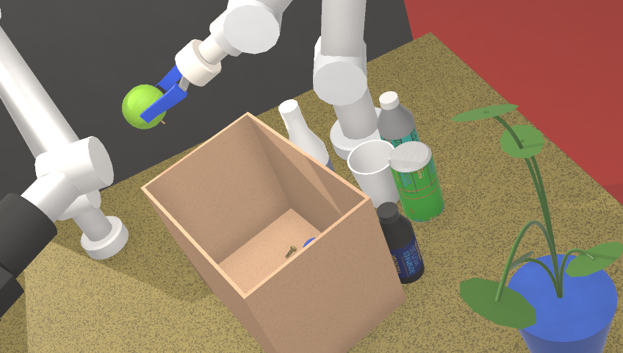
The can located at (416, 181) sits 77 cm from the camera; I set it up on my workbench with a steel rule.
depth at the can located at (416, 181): 77 cm
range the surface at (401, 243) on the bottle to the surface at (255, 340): 19.8 cm
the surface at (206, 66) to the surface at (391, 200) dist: 27.8 cm
